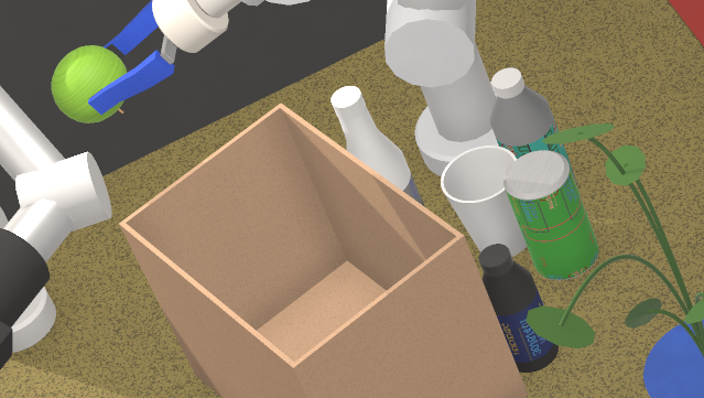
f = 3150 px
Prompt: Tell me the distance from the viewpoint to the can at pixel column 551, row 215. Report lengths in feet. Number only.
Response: 9.9

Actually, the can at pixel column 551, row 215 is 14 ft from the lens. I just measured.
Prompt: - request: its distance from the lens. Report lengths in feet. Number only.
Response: 14

